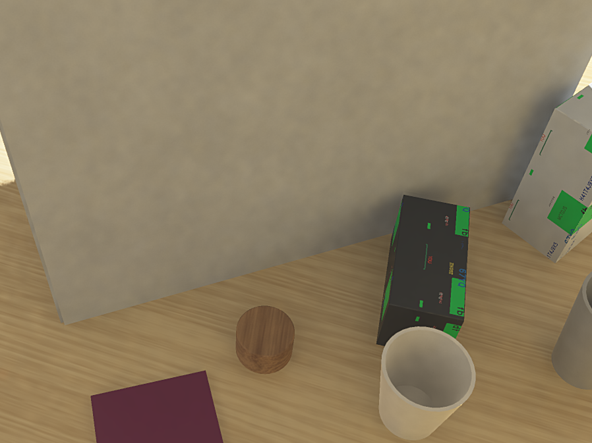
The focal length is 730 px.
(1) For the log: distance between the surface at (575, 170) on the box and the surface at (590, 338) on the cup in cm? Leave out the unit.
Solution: 15.5
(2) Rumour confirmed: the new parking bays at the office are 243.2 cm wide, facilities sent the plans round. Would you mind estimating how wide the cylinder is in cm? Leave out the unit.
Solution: 5
